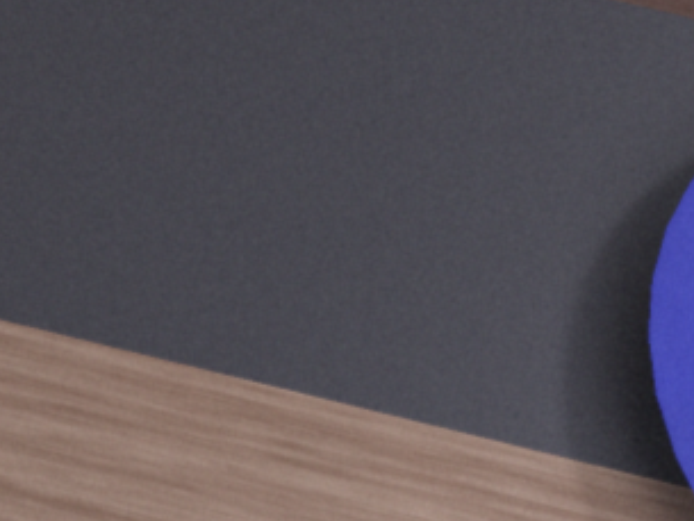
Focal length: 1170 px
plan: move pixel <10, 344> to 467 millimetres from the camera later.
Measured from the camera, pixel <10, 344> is 316 millimetres away.
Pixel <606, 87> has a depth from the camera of 363 millimetres.
